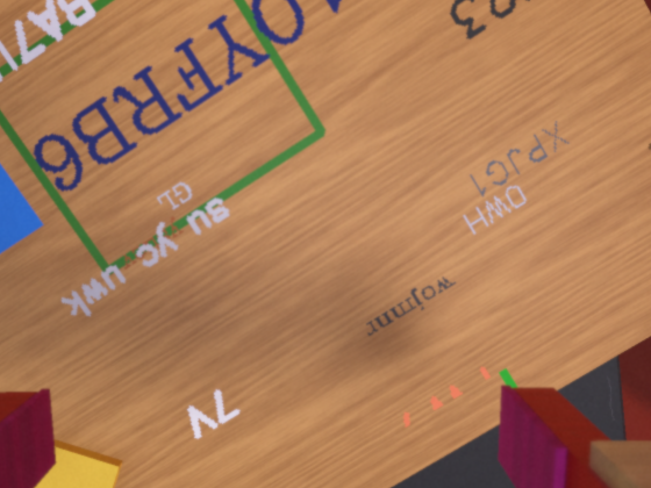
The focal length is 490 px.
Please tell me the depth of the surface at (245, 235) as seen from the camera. 6.3 inches
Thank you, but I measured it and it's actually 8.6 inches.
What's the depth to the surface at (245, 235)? 8.6 inches
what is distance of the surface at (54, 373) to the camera 8.9 inches
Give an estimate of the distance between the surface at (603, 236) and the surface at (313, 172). 5.2 inches
